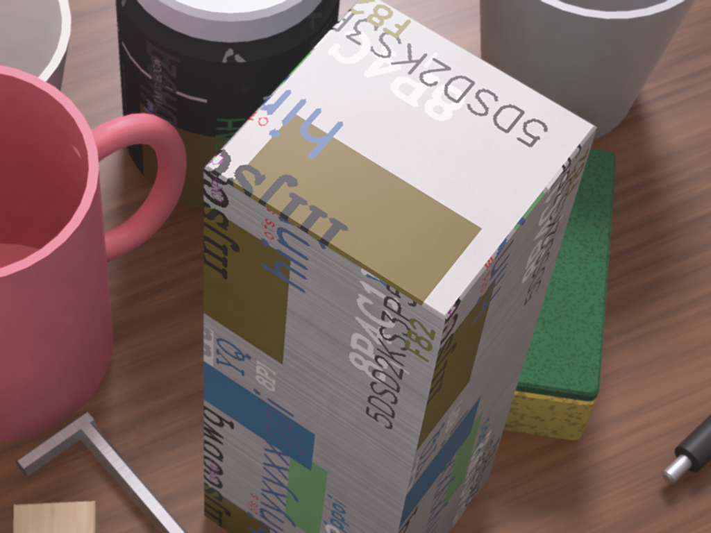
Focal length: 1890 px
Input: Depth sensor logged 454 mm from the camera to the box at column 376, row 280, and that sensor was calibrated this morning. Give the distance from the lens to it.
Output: 454 mm
